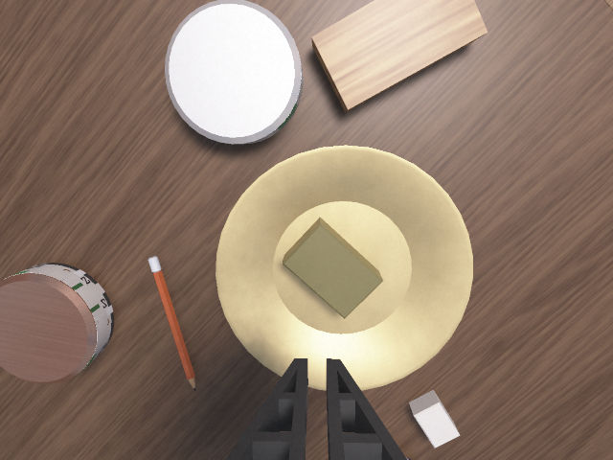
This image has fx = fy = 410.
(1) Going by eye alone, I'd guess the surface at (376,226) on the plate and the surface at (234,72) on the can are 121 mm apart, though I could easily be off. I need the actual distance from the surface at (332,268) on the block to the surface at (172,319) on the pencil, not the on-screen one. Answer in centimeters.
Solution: Close to 13.3 centimeters.
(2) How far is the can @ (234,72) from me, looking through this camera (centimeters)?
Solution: The depth is 25.1 centimeters.
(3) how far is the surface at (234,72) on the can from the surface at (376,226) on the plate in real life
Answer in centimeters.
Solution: Looks like 14.2 centimeters.
